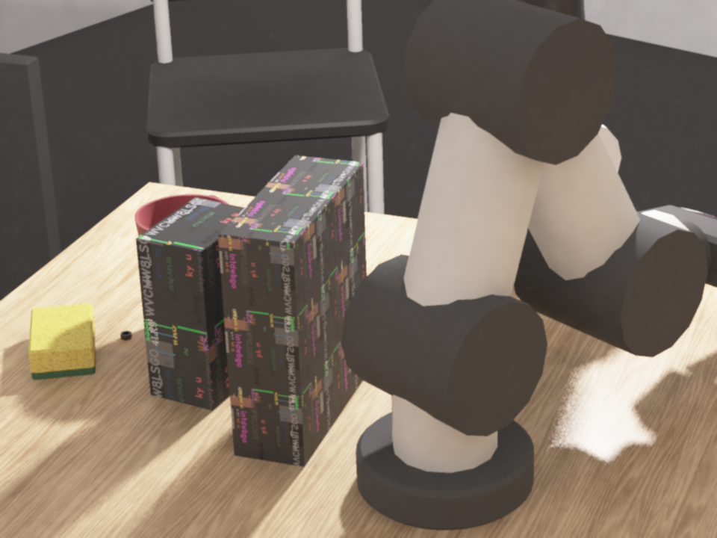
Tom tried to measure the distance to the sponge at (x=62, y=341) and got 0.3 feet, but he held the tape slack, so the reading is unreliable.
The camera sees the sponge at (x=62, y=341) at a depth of 5 feet.
